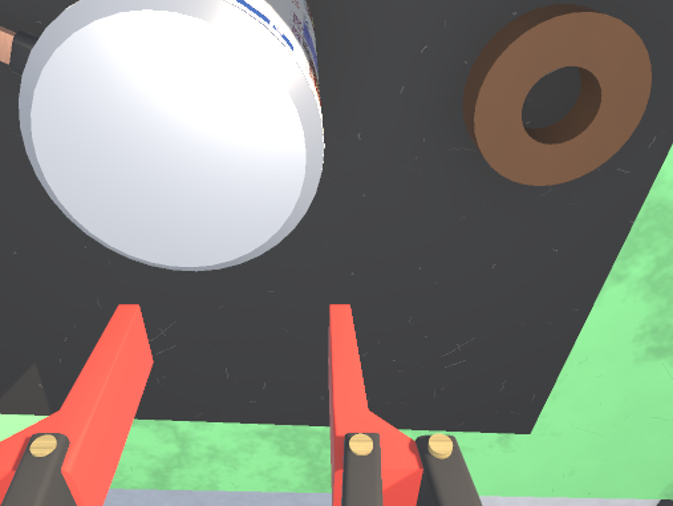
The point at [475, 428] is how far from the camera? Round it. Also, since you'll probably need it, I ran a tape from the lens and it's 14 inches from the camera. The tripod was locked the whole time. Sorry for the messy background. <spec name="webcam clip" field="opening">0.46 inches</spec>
14 inches
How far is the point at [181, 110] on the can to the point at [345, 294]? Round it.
8 inches
